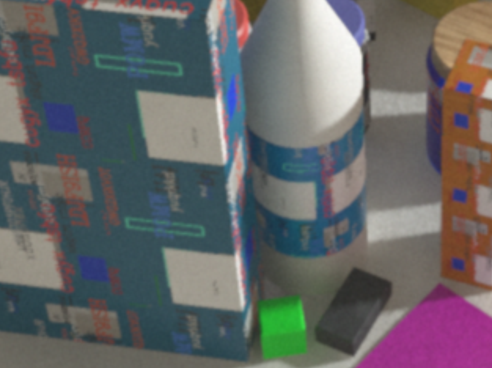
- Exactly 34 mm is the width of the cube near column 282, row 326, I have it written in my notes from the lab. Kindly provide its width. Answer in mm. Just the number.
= 34
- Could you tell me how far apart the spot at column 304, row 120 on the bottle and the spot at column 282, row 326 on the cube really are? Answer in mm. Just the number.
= 195
